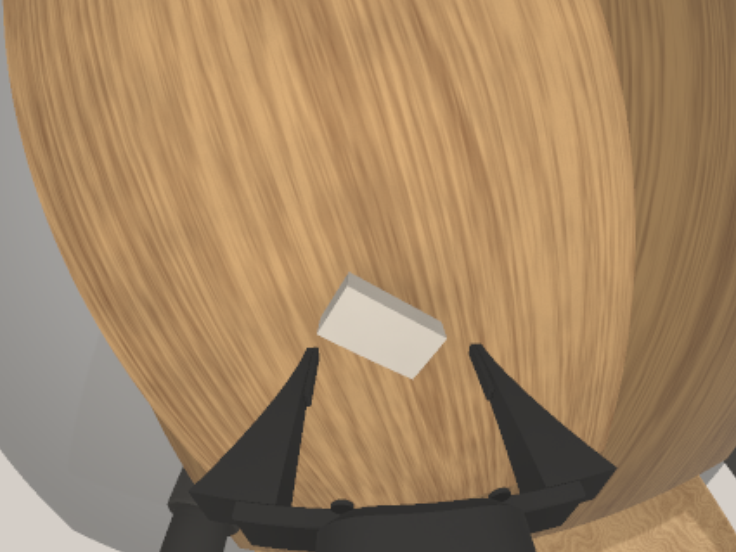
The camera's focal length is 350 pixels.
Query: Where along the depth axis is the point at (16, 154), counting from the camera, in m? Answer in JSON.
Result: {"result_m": 0.944}
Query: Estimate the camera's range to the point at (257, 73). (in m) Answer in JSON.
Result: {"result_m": 0.154}
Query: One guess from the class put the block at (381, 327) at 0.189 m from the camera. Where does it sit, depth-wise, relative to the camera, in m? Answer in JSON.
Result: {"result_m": 0.193}
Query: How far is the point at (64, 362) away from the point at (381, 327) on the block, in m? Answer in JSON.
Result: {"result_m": 2.155}
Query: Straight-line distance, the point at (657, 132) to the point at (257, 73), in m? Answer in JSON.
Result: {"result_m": 0.249}
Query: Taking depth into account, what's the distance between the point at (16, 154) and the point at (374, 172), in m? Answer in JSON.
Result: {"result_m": 1.867}
